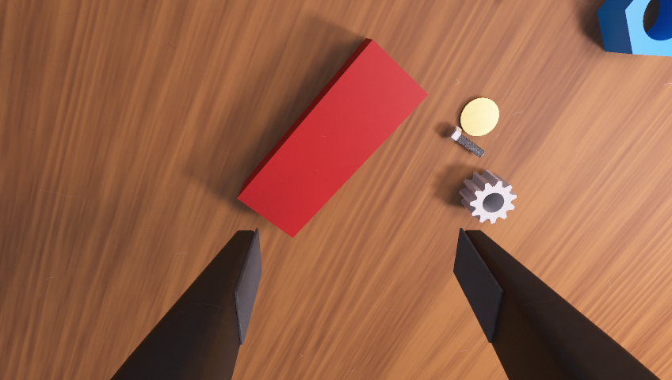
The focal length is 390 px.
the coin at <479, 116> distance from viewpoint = 220mm
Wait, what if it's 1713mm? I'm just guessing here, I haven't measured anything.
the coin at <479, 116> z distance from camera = 220mm
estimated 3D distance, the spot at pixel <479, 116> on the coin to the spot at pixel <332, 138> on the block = 87mm
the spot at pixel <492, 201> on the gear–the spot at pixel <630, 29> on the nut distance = 108mm
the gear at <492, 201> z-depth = 235mm
